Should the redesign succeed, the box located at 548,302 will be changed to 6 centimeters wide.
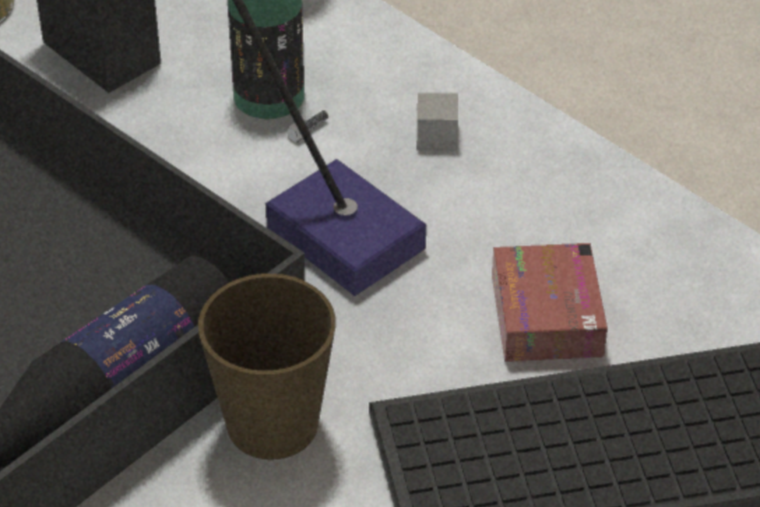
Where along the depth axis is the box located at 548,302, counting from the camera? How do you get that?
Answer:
Physical span ~ 7.2 cm
Edge pixels: (496, 304), (601, 299)
Span in pixels = sqrt((601 - 496)**2 + (304 - 299)**2) = 105 px
Focal length ~ 1980 px
Depth = focal length * physical span / span in pixels = 1980 * 7.2 / 105 = 135.8 cm
